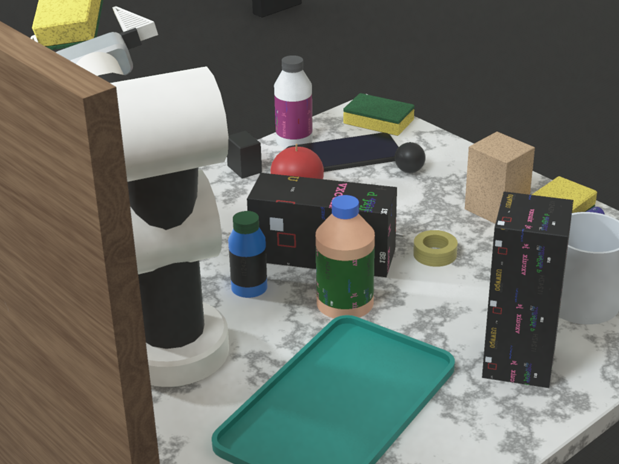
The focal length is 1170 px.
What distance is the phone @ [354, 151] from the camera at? 166.7 cm
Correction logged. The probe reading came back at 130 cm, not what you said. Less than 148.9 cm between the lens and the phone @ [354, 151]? Yep
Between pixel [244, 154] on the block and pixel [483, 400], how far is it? 42.4 cm
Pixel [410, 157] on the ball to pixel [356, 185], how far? 15.7 cm
